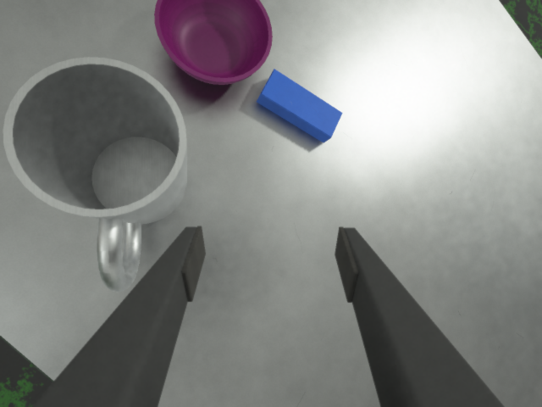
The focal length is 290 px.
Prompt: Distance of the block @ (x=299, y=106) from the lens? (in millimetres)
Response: 239

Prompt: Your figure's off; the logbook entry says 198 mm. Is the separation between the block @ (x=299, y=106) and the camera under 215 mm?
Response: Yes

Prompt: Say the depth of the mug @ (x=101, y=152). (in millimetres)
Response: 171

